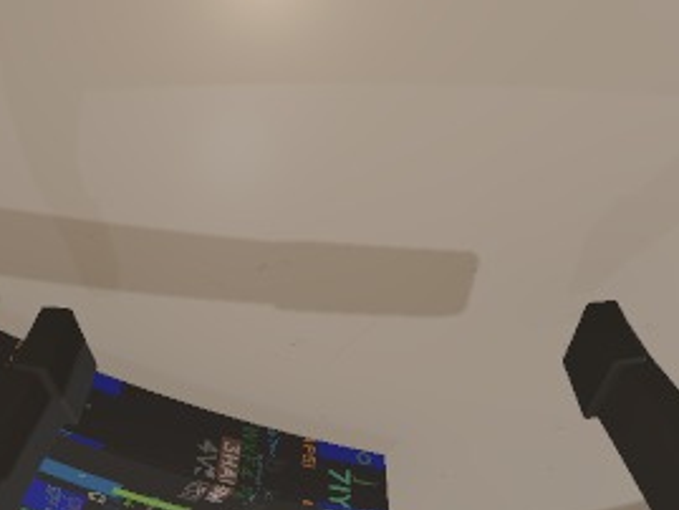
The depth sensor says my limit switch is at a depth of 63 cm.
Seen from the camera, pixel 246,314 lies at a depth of 12.5 cm.
